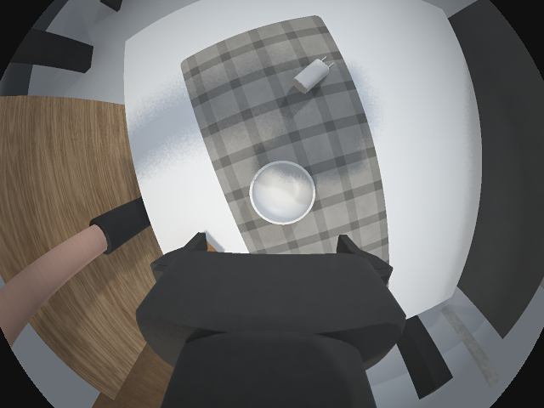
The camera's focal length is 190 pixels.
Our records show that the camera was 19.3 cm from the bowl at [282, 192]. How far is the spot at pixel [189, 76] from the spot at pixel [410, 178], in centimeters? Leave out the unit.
28.7

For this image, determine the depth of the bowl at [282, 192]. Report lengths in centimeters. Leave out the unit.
19.3

